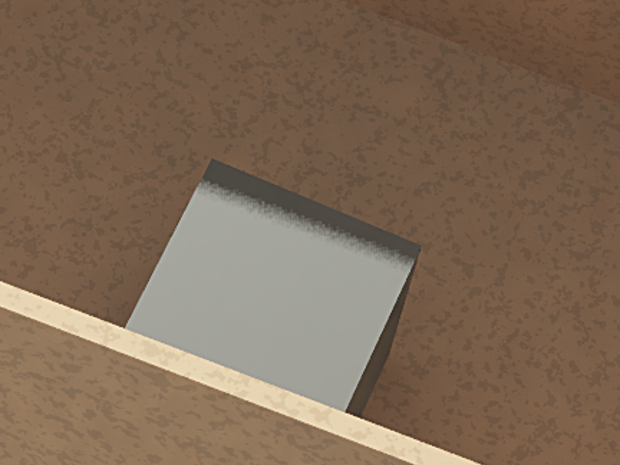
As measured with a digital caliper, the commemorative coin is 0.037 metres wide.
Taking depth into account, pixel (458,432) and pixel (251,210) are 0.073 metres apart.
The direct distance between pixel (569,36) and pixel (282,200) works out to 0.1 metres.
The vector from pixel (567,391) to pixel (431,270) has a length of 0.041 metres.
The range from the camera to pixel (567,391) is 0.76 metres.
